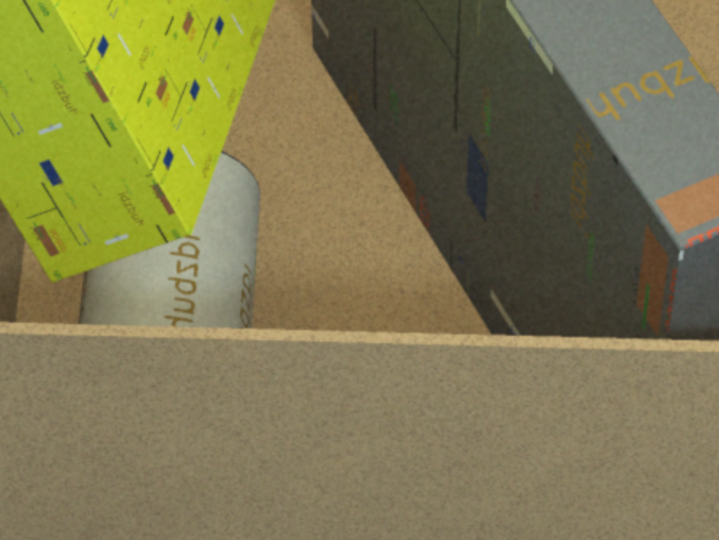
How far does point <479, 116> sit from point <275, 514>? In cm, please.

Estimated: 18.7 cm.

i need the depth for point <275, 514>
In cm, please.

Point <275, 514> sits about 123.3 cm away.

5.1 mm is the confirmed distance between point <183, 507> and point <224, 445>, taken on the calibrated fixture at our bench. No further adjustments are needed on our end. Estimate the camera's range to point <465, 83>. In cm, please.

Looks like 128.9 cm.

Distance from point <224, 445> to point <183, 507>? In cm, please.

Roughly 5.1 cm. The 5.1 mm figure must have the wrong number or unit.

